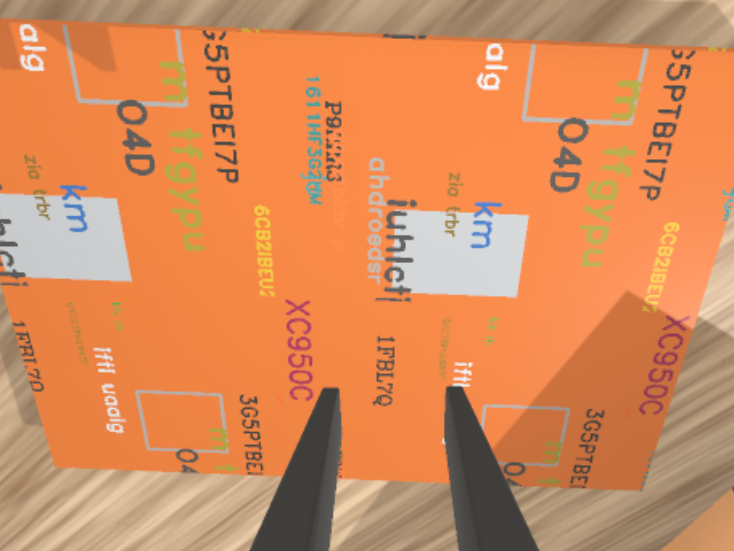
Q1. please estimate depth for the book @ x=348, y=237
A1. That's 15.3 cm.

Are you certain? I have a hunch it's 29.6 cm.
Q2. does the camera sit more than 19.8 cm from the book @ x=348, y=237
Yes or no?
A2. no

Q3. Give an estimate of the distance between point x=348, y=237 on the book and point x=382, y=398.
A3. ~6 cm

